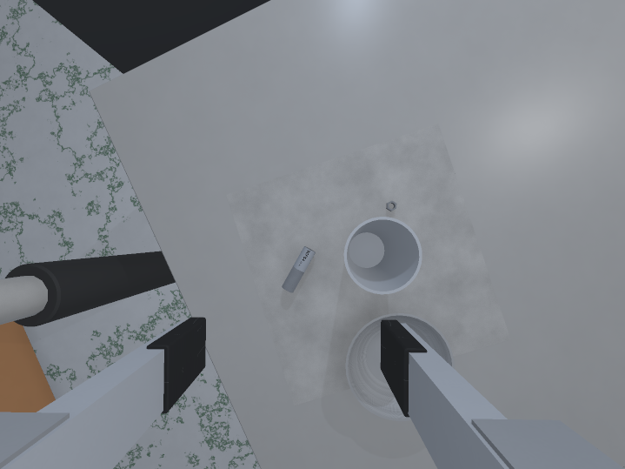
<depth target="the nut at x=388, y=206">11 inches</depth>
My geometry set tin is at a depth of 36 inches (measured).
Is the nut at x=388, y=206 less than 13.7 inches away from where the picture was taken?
Yes.
